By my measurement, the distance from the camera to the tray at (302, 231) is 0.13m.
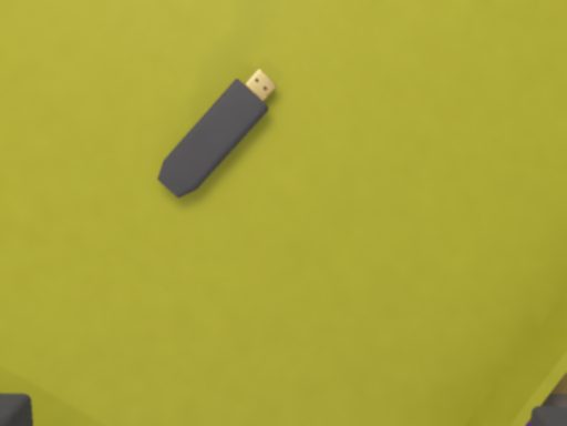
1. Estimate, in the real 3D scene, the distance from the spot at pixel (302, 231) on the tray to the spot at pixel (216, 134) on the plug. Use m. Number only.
0.033
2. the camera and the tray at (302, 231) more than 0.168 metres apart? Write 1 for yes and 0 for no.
0
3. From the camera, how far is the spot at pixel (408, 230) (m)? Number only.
0.13
